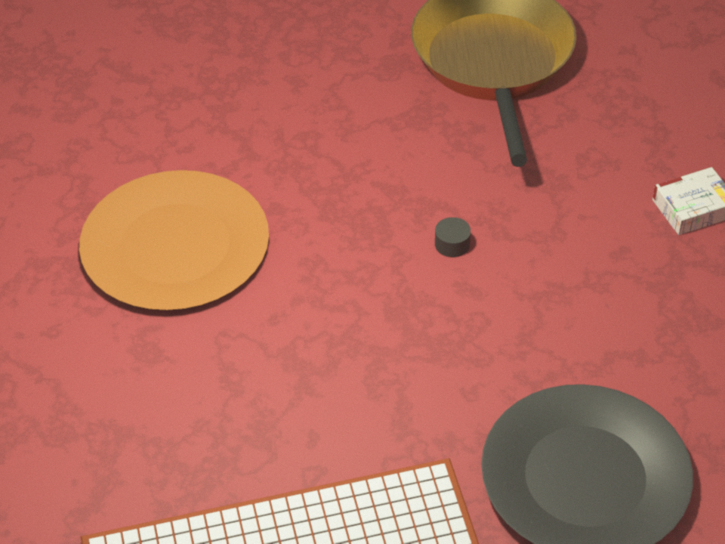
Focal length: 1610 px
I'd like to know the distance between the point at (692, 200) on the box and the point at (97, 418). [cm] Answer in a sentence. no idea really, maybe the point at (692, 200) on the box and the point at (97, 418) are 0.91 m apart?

The 3D distance between the point at (692, 200) on the box and the point at (97, 418) comes to 83 cm.

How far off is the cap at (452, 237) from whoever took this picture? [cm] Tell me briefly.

The depth at the cap at (452, 237) is 209 cm.

